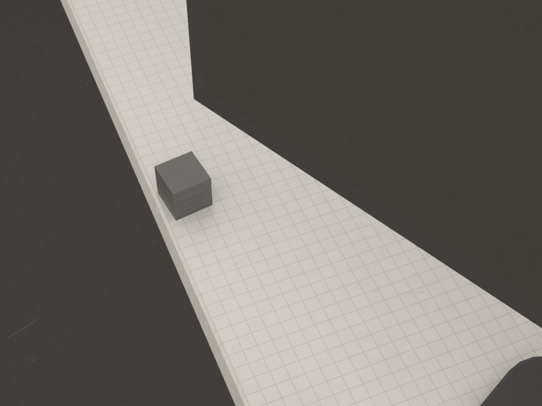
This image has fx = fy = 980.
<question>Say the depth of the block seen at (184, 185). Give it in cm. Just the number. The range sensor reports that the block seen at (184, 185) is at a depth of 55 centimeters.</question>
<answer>55</answer>
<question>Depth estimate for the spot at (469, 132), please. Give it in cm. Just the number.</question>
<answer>31</answer>
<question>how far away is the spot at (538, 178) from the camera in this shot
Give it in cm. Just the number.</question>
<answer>30</answer>
